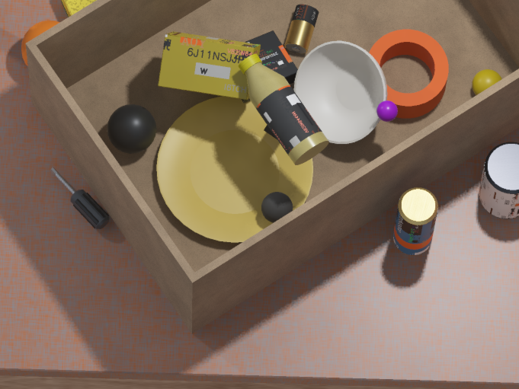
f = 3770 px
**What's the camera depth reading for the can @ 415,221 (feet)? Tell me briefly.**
The can @ 415,221 sits 16.4 ft from the camera.

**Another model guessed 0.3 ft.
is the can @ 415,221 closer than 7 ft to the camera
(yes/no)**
No

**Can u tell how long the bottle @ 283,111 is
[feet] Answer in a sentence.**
The true length of the bottle @ 283,111, not its pixel size, is 0.5 ft.

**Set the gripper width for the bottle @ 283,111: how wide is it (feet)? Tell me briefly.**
The bottle @ 283,111 has a width of 0.2 ft.

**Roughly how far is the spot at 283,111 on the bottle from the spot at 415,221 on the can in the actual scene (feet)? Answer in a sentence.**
A straight line from the spot at 283,111 on the bottle to the spot at 415,221 on the can would be 0.7 ft long.

